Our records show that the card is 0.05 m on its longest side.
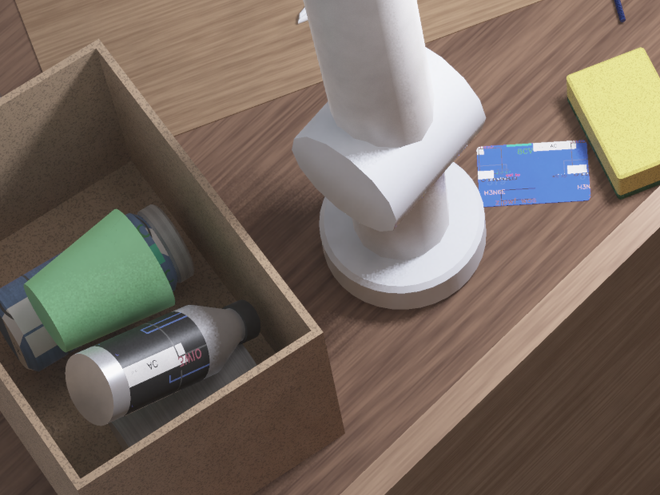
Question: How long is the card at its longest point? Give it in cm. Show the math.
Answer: Actual size ~ 5.0 cm, as given
No estimate is needed, so the answer is 5.0 cm.
